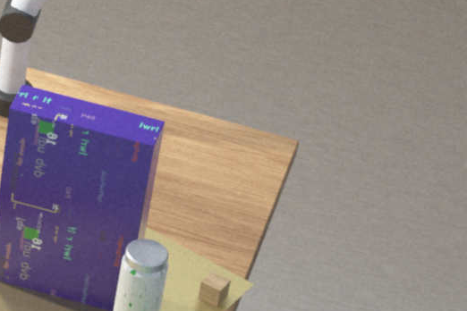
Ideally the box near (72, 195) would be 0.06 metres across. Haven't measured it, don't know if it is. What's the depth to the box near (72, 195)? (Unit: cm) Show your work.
Real size ≈ 19.9 cm
Edges: (0, 180), (147, 218)
Apparent size = √((147 - 0)² + (218 - 180)²) = 152 px
Focal length ≈ 2410 px
Depth = focal length × real size / apparent size = 2410 × 19.9 / 152 = 315.5 cm
